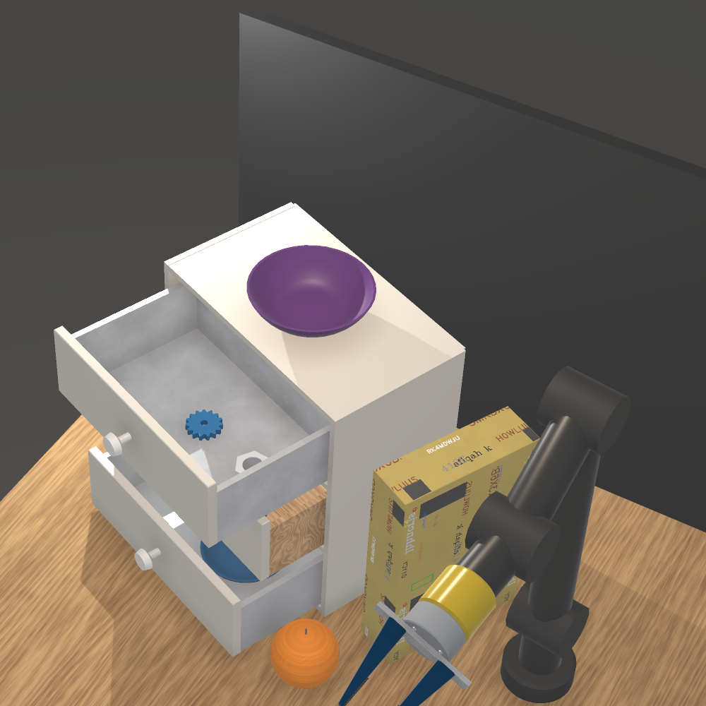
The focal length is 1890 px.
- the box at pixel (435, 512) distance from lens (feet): 7
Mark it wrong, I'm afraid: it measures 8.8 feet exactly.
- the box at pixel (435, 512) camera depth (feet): 8.8
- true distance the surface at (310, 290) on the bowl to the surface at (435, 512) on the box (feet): 1.3
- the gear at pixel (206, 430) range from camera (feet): 9.2
